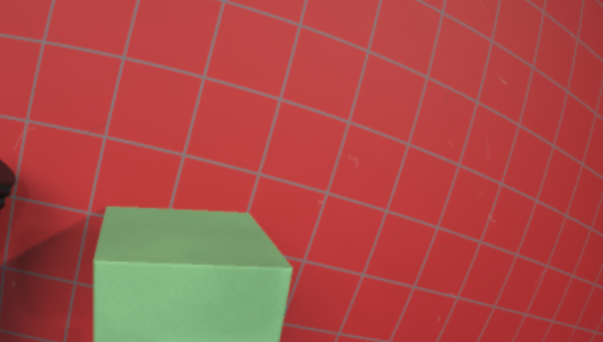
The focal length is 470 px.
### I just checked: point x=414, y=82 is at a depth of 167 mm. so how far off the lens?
167 mm

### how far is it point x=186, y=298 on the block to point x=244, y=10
roughly 90 mm

